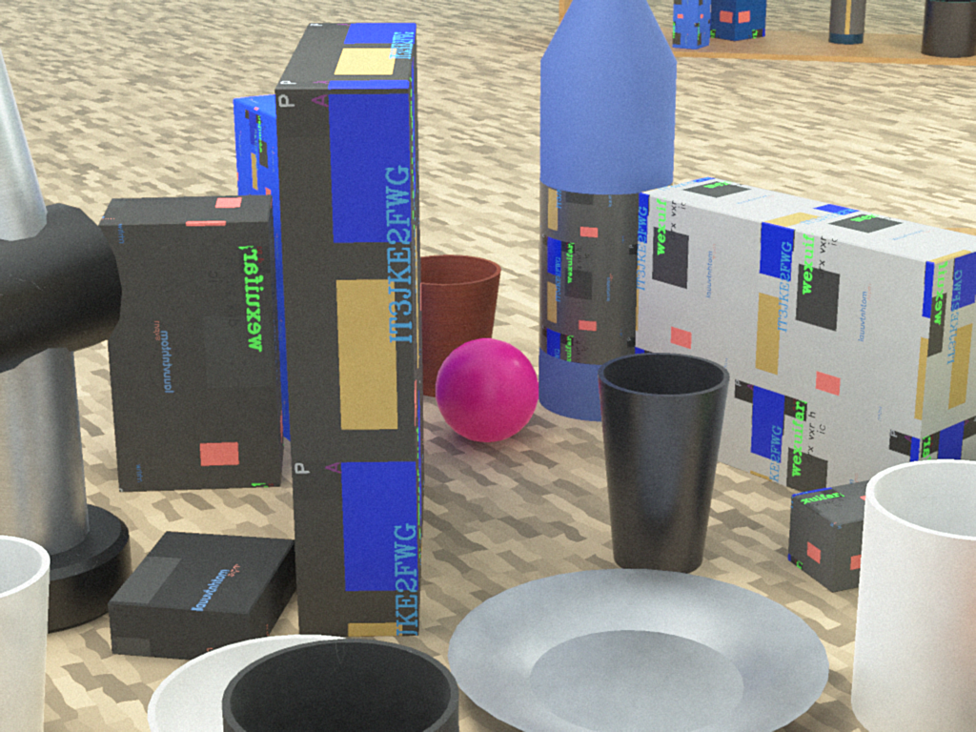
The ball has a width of 6.5 centimetres.
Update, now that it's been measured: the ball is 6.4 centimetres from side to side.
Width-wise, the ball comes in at 6.4 centimetres.
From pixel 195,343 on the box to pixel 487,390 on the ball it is 18.3 centimetres.
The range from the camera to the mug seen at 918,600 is 75.3 centimetres.
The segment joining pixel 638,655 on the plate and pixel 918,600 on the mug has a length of 15.4 centimetres.
